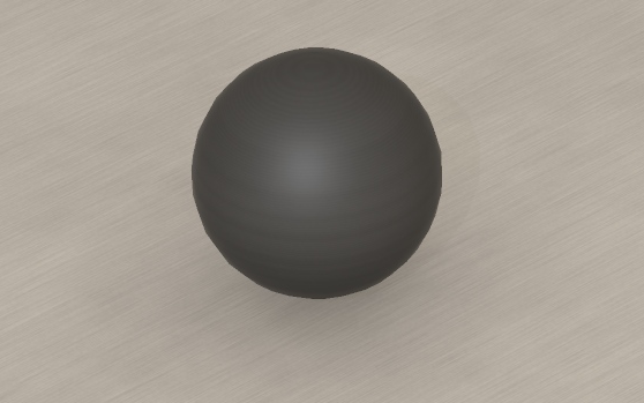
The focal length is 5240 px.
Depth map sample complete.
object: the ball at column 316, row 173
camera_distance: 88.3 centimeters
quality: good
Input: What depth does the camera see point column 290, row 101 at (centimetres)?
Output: Roughly 88.7 centimetres
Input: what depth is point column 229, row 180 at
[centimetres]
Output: Roughly 88.9 centimetres
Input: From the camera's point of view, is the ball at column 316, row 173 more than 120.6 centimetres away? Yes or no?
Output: No
